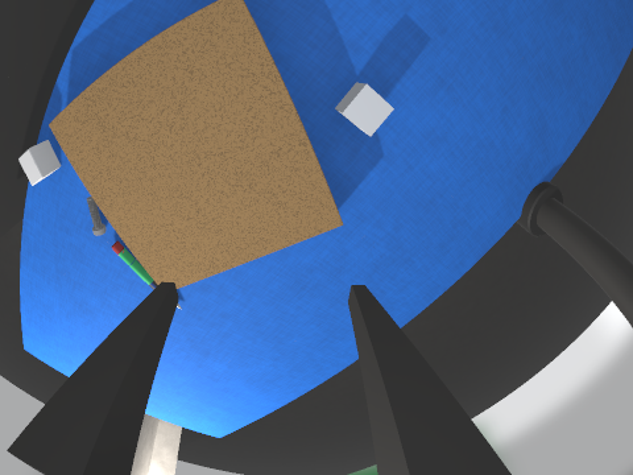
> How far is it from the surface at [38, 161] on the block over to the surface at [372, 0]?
~40.2 centimeters
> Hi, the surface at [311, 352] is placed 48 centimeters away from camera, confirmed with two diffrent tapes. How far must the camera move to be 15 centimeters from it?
33 centimeters
